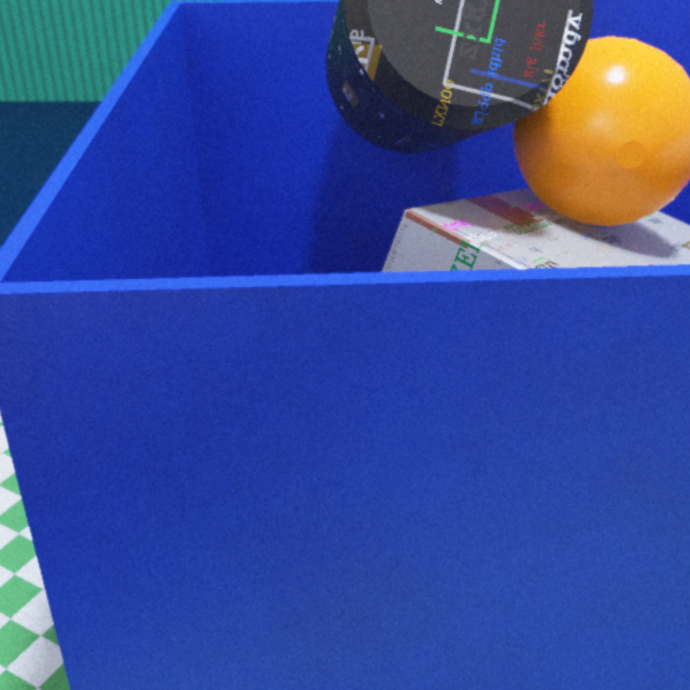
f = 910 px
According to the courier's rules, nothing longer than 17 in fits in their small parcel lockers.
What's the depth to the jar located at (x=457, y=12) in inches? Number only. 10
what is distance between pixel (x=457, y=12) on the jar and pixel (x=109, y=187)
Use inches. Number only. 5
